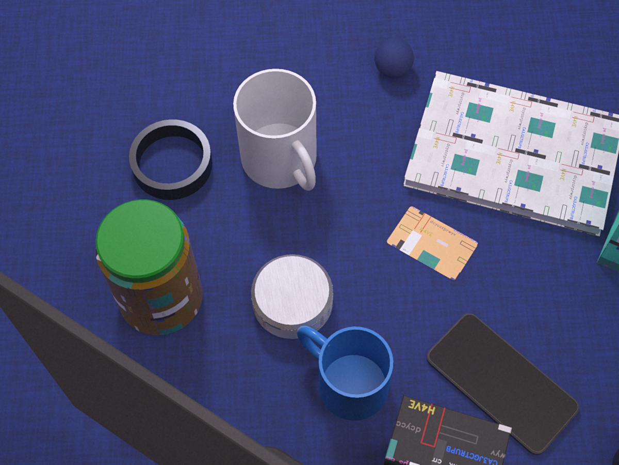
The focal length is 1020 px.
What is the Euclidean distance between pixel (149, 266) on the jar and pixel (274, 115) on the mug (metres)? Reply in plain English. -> Roughly 0.296 metres in a straight line.
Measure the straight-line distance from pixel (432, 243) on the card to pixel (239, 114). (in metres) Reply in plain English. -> roughly 0.252 metres
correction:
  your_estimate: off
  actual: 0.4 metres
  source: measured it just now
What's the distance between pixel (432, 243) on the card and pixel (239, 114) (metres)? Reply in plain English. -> 0.4 metres
